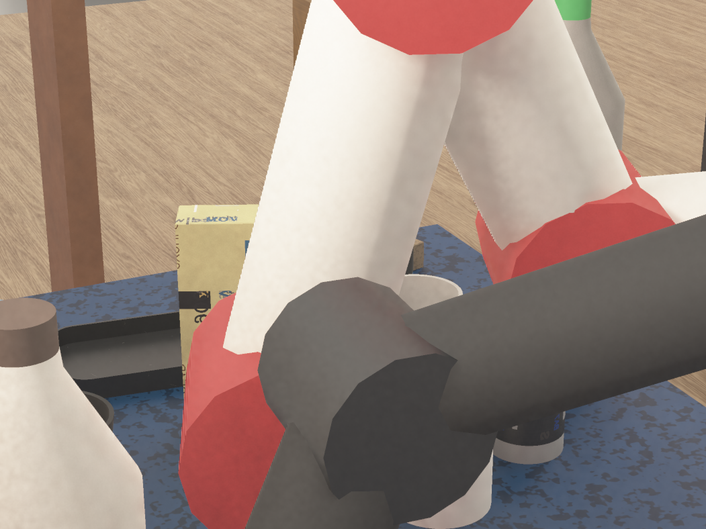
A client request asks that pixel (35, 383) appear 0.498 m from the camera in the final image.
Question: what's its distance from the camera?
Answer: About 0.584 m.

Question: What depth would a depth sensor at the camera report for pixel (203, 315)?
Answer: 1.078 m from the camera.

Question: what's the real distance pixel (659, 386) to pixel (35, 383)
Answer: Approximately 0.725 m.

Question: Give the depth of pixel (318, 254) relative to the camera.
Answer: Roughly 0.713 m.

